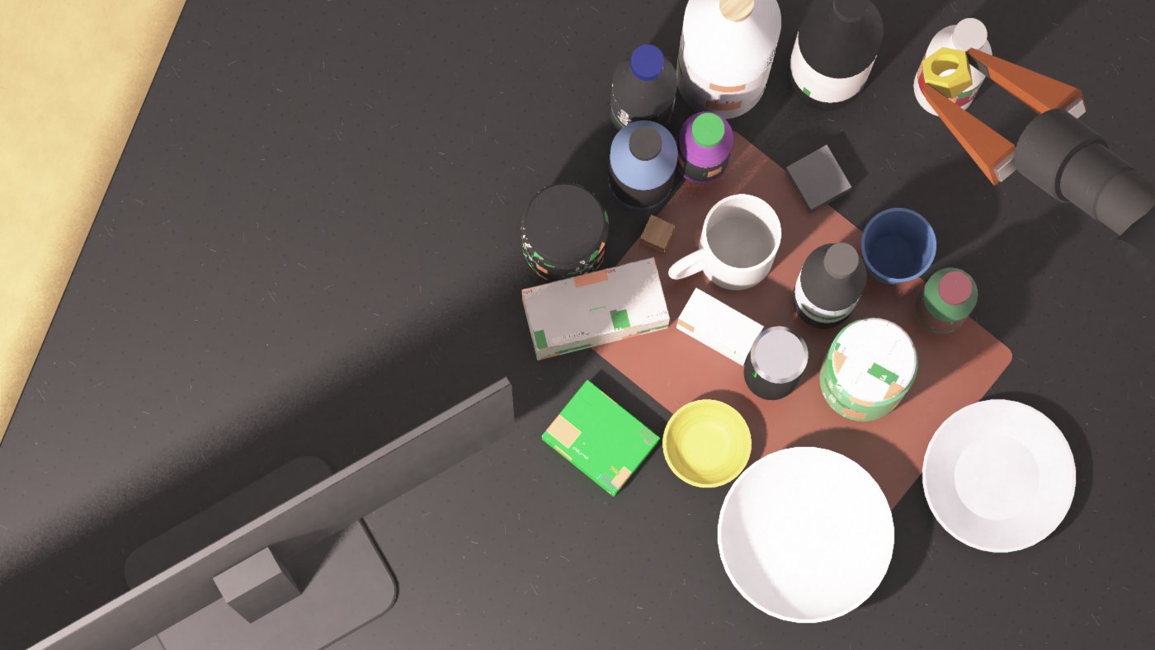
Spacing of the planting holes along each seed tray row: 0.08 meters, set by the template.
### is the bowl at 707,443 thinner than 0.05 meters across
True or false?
false

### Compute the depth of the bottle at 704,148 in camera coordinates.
In camera coordinates, the bottle at 704,148 has a depth of 3.58 meters.

